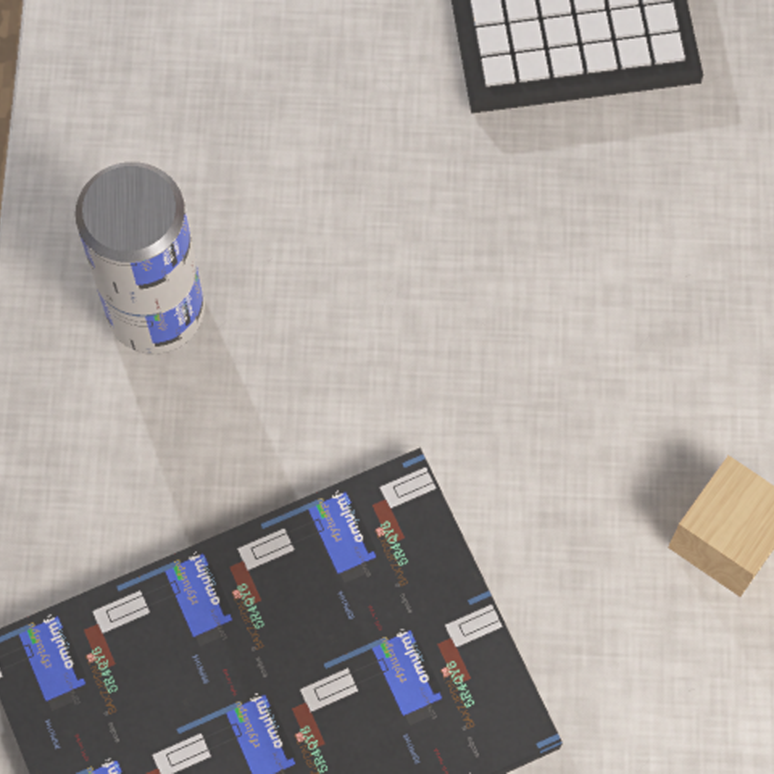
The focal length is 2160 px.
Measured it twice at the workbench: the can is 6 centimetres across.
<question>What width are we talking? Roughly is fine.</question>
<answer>6 centimetres</answer>
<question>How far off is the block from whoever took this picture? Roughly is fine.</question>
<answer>Roughly 127 centimetres</answer>
